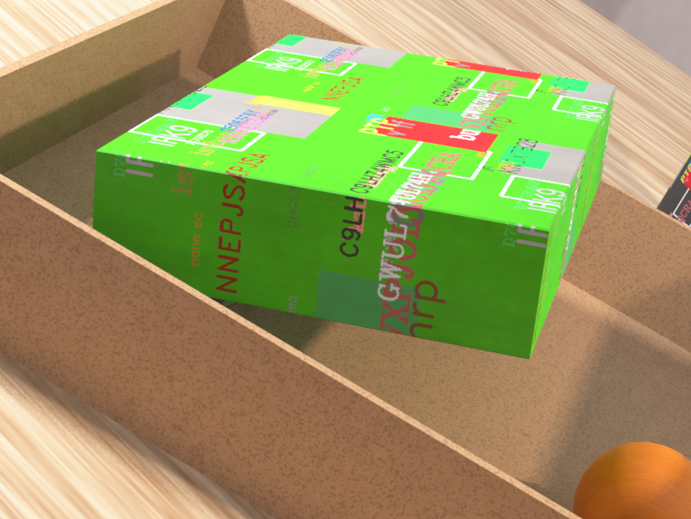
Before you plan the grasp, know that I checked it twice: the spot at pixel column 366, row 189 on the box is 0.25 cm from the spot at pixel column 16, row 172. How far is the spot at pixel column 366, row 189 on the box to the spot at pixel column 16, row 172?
That 0.25 cm doesn't fit this picture. I'd estimate 0.25 m.
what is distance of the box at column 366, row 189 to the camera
0.66 m
